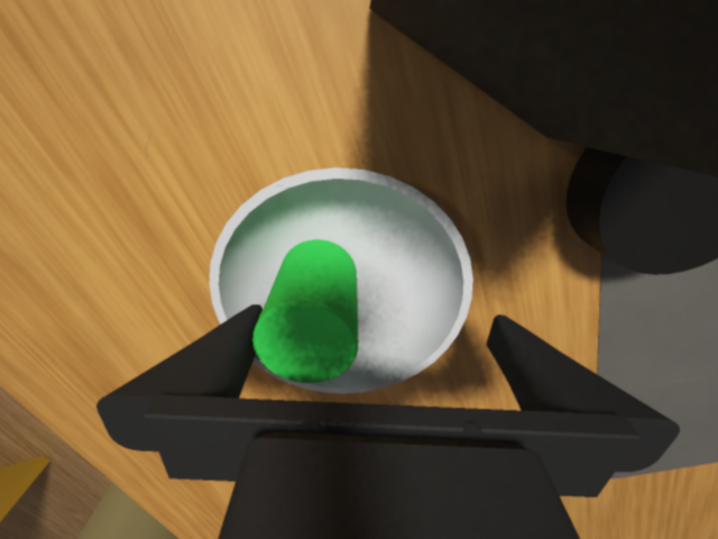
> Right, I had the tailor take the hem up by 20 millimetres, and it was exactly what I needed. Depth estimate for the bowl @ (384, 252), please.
About 136 millimetres.
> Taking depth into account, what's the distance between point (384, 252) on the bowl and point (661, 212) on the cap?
About 93 millimetres.
